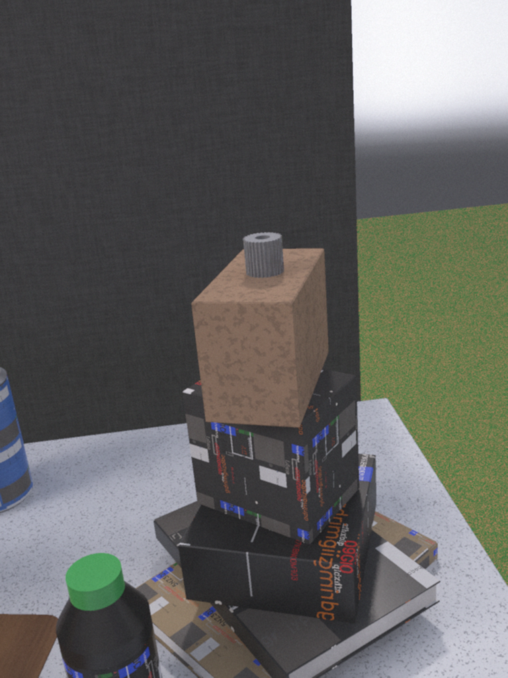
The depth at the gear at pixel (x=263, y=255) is 394 mm.
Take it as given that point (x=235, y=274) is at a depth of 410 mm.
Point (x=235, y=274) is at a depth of 410 mm.
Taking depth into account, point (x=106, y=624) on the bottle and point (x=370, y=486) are 204 mm apart.
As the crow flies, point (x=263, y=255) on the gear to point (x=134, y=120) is 445 mm.
